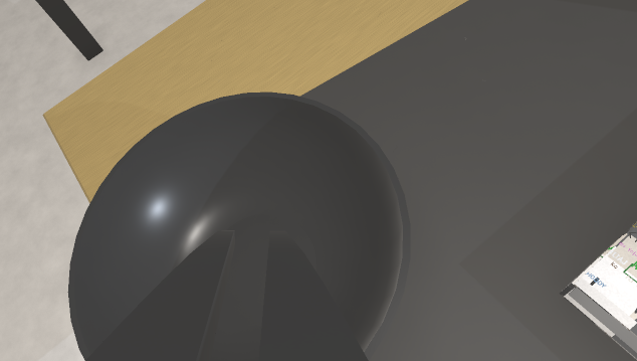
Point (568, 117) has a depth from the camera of 255 millimeters.
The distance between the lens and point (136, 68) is 335 millimeters.
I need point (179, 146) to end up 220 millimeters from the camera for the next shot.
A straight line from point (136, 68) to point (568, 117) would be 298 millimeters long.
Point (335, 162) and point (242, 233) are 67 millimeters apart.
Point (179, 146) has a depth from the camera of 239 millimeters.
